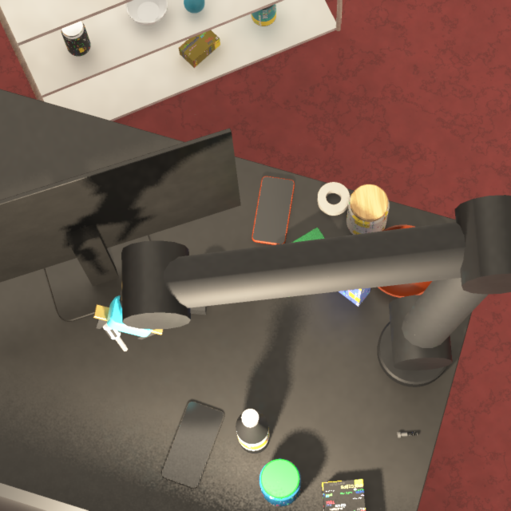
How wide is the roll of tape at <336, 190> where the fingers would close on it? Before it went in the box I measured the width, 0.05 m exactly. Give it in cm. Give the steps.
Real span ≈ 5.0 cm, as given
Answer: 5.0 cm
